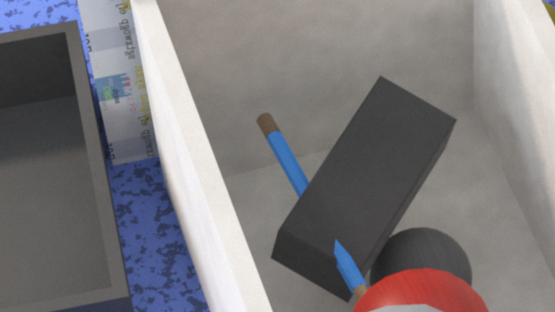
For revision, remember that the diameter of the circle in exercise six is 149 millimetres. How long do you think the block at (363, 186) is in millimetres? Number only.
117
